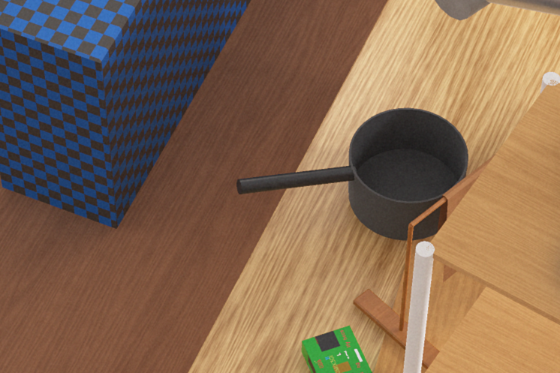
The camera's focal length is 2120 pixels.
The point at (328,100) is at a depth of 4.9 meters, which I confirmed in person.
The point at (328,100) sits 4.9 meters from the camera.
